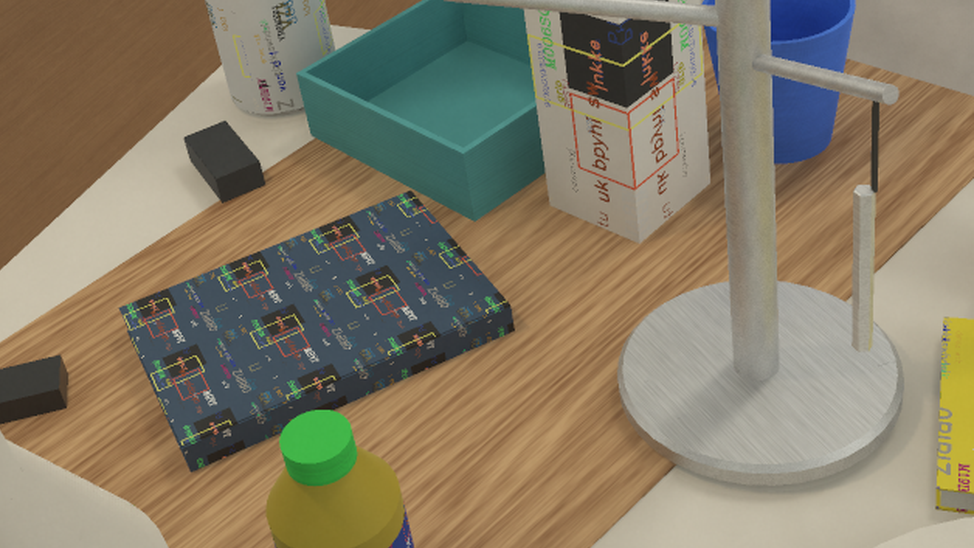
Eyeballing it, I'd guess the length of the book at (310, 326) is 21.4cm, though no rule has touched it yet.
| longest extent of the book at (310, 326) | 19.4cm |
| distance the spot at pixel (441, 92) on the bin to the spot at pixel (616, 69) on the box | 25cm |
